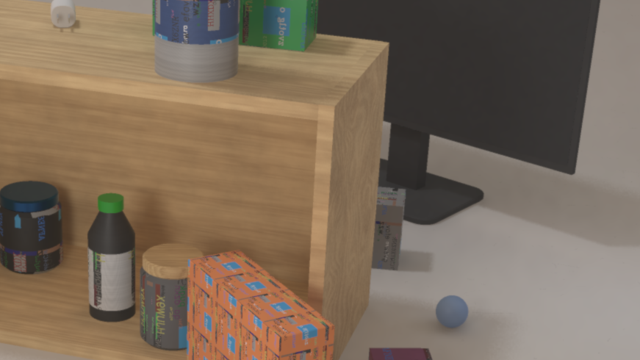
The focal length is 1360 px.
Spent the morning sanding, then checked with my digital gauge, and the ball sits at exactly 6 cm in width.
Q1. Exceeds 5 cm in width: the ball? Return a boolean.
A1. true

